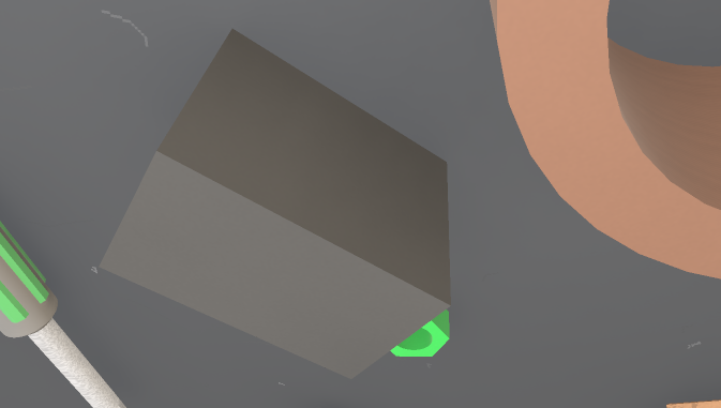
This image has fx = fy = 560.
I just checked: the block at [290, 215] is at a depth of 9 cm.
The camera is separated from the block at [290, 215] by 9 cm.
